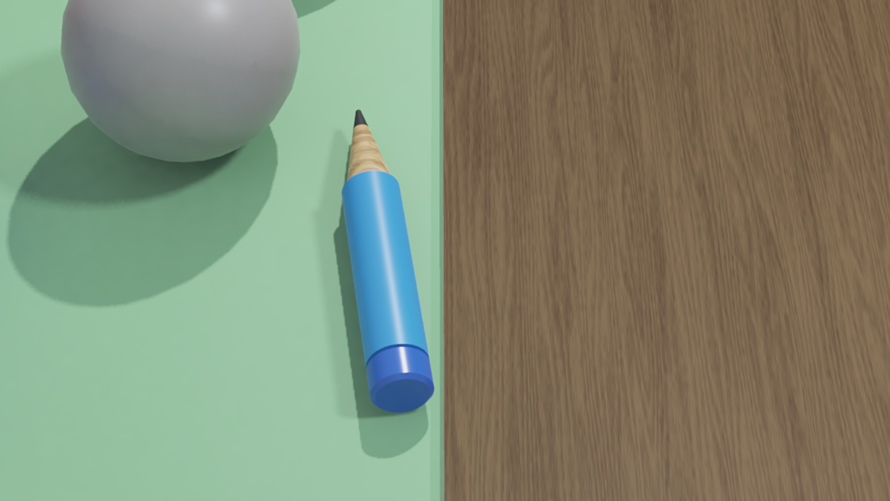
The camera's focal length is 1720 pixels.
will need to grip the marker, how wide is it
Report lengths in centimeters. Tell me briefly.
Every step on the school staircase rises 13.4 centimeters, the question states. 1.3 centimetres, roughly.
